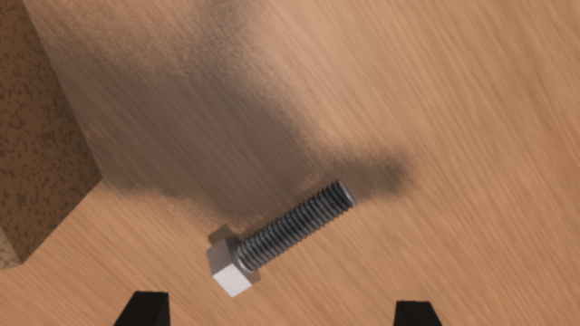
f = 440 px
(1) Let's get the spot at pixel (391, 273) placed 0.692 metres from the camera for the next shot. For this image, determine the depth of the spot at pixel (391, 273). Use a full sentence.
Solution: The spot at pixel (391, 273) sits 0.231 metres from the camera.
